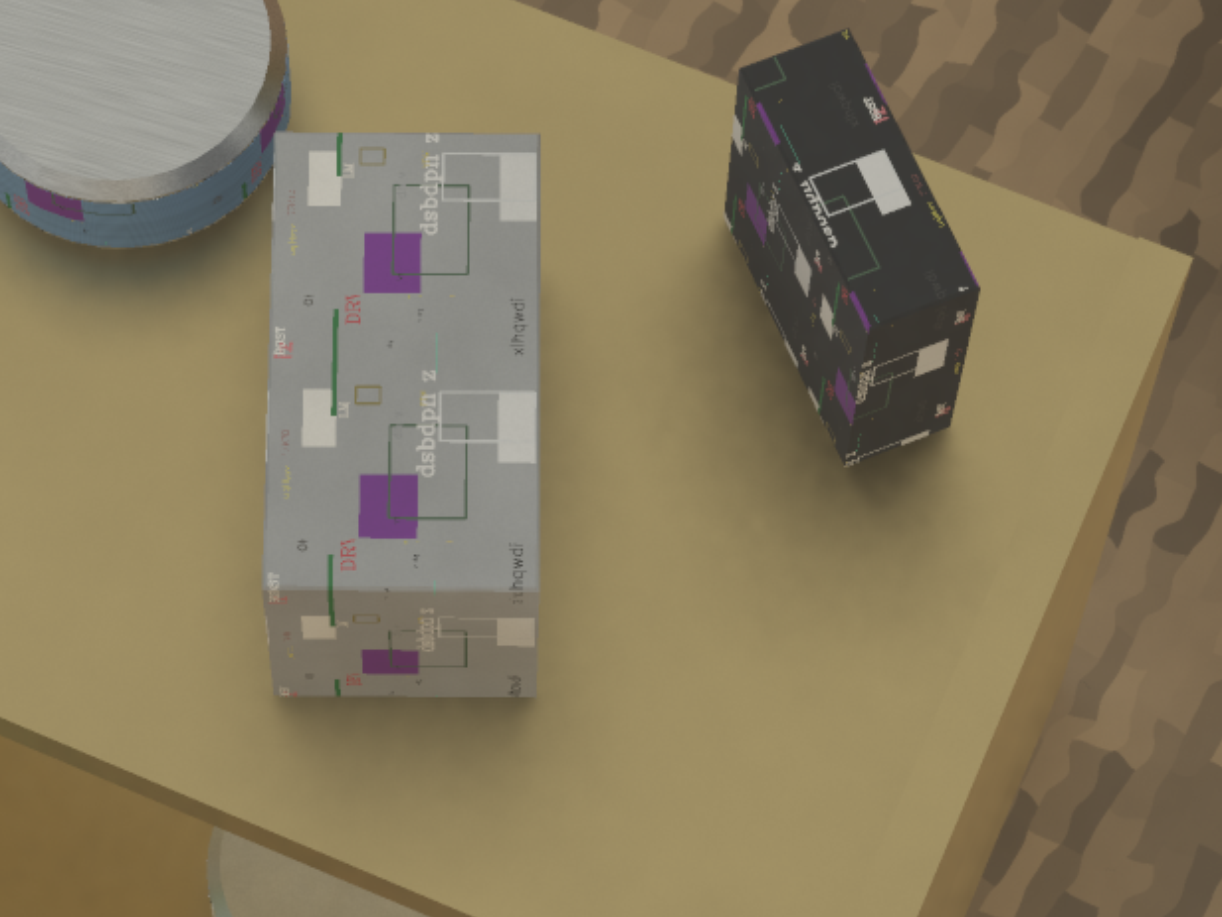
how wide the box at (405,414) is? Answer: Around 6.4 cm, I'd say.
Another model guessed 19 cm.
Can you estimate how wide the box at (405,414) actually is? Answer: 6.4 cm, roughly.
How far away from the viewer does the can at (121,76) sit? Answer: That's 120.7 cm.
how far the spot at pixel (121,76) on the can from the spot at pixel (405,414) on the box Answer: 13.6 cm
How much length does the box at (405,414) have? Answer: That's around 13.6 cm.
